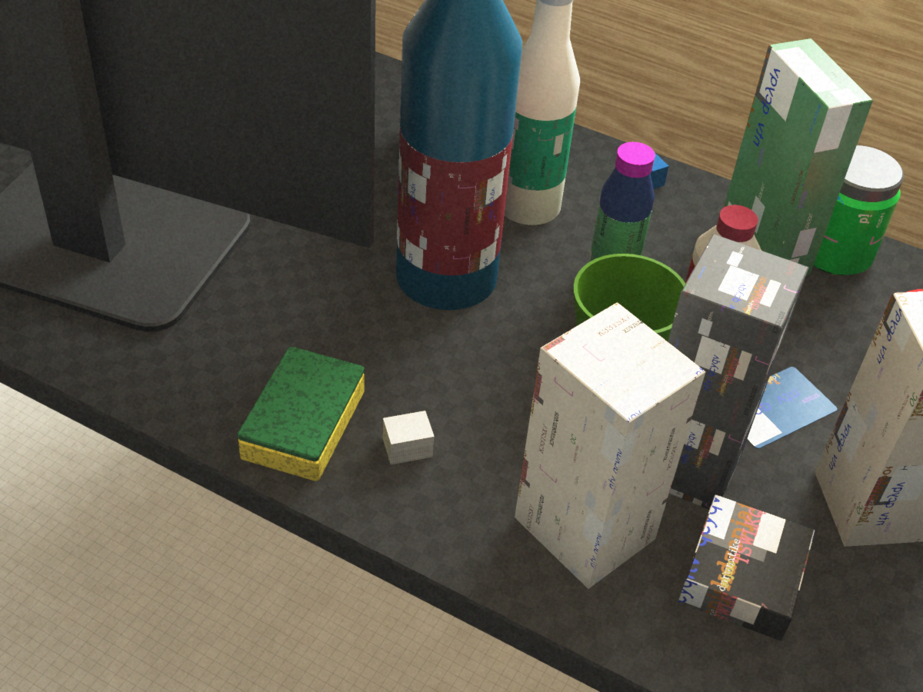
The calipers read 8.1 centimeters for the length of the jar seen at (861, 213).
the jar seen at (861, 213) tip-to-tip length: 8.1 centimeters.
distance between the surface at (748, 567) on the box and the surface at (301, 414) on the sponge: 24.6 centimeters.
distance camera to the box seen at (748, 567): 59.6 centimeters.
